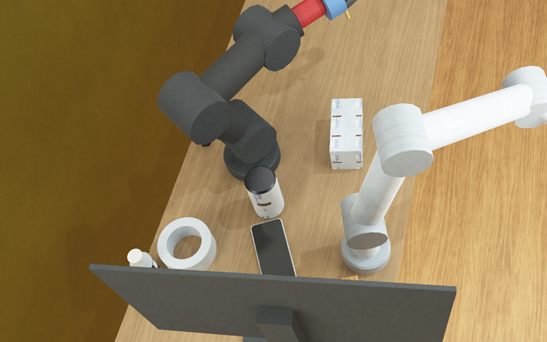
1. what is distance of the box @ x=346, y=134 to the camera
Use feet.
4.3
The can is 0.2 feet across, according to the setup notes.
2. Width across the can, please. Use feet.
0.2
